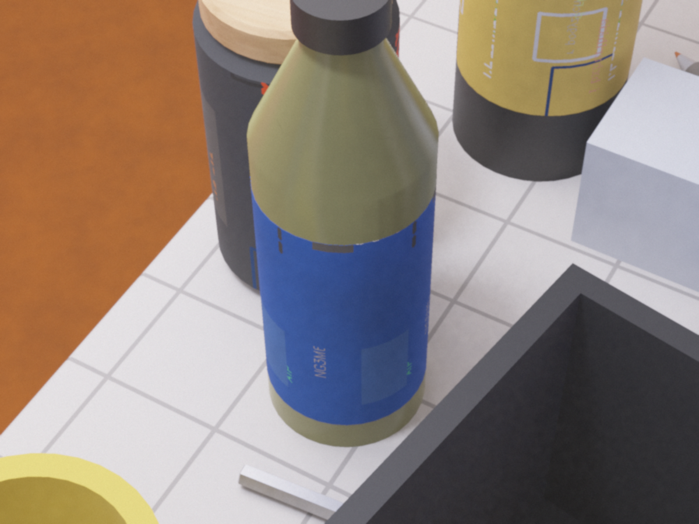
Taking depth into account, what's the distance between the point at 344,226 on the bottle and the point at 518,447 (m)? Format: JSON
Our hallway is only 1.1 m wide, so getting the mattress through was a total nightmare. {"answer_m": 0.092}
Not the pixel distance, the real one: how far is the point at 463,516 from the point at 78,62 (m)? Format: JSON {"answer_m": 1.657}
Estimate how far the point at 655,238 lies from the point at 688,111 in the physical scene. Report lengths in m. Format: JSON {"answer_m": 0.053}
